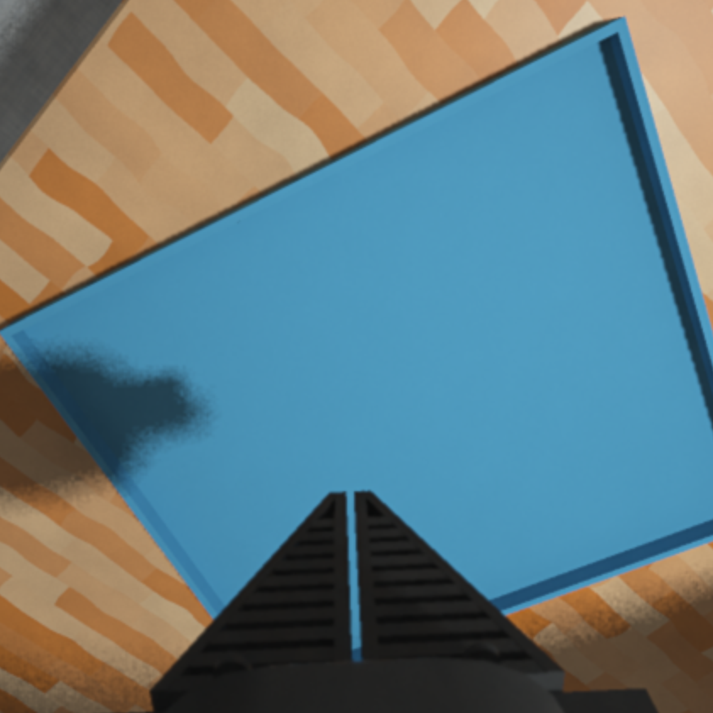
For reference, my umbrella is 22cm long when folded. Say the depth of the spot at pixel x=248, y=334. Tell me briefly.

Approximately 26.7cm.

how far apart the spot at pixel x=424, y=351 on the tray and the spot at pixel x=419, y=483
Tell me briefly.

Somewhere around 6.3cm.

